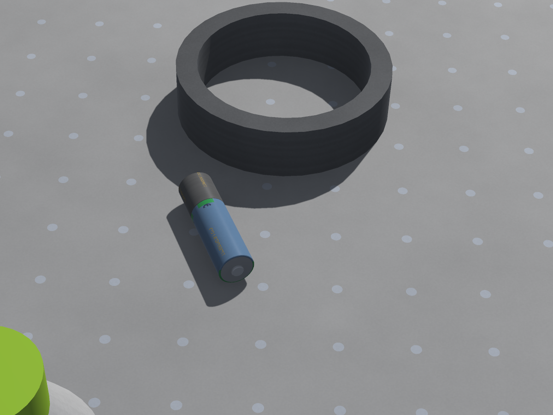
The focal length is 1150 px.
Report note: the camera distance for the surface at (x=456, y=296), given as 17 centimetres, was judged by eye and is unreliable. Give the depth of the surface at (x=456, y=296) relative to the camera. 43.7 centimetres
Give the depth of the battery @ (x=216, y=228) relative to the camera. 44 centimetres
